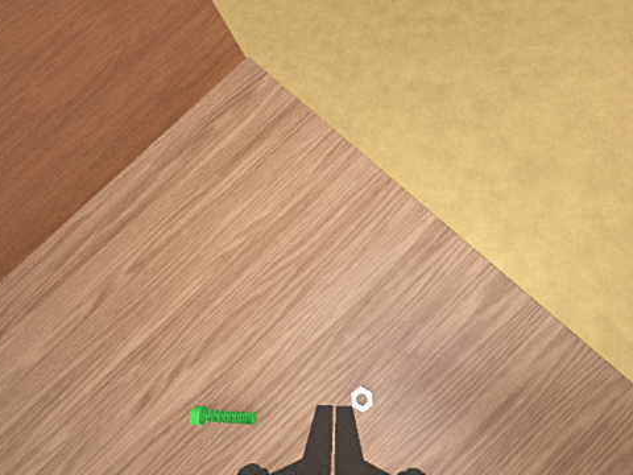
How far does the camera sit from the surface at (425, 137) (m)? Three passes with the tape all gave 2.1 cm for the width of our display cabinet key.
About 1.205 m.
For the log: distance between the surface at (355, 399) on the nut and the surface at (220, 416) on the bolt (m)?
About 0.145 m.
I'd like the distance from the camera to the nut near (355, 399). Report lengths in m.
About 0.35 m.
